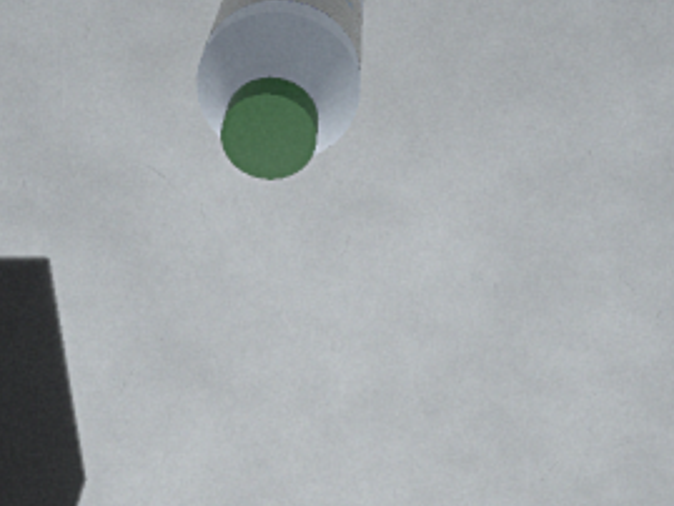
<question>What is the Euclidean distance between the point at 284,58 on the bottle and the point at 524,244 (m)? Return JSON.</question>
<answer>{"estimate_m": 0.192}</answer>
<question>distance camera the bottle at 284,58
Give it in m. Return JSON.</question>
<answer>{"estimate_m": 0.342}</answer>
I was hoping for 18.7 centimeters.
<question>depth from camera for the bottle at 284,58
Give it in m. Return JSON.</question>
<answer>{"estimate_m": 0.342}</answer>
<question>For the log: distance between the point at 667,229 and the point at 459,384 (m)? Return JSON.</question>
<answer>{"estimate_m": 0.128}</answer>
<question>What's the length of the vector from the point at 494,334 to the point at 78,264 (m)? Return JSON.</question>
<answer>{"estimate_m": 0.199}</answer>
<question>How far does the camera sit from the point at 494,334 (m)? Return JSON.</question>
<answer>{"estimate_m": 0.522}</answer>
